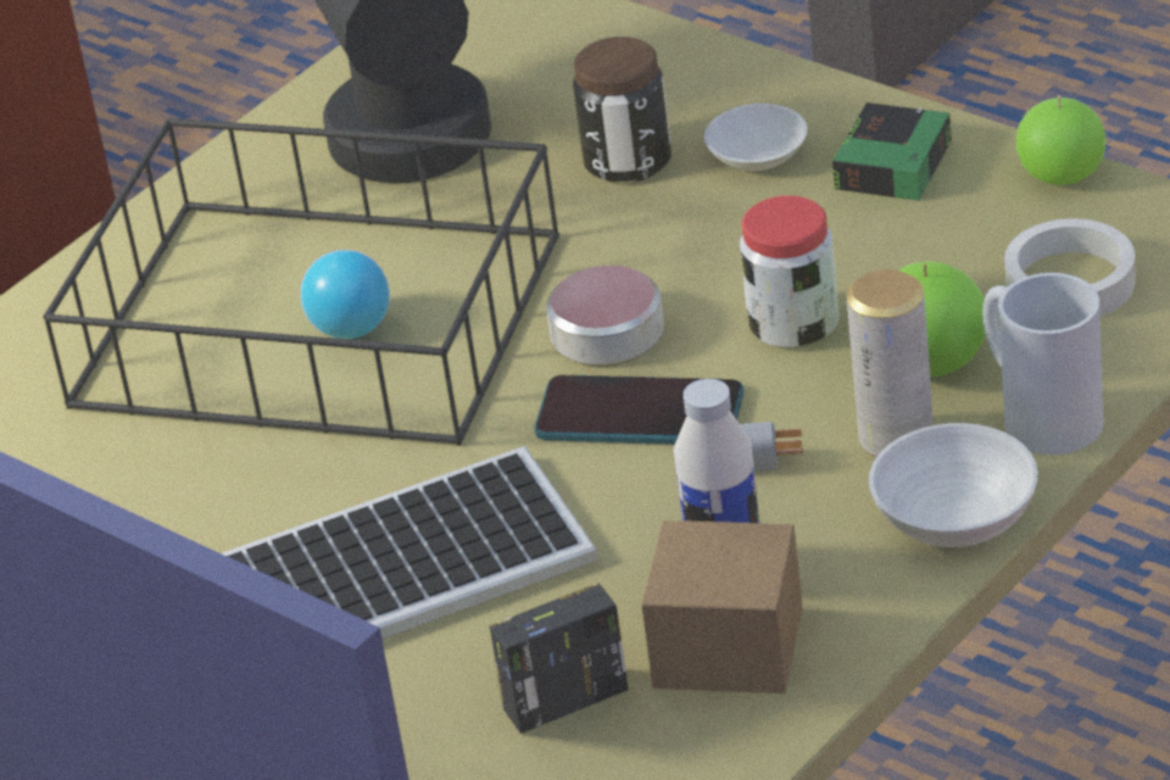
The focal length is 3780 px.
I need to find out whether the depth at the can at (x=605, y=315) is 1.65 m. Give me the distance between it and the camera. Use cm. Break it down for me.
Real size ≈ 8.3 cm
Endpoints: (548, 323), (660, 307)
Size in the image = sqrt((660 - 548)^2 + (323 - 307)^2) = 113 px
Depth = focal length * real size / size in the image = 3780 * 8.3 / 113 = 277.6 cm
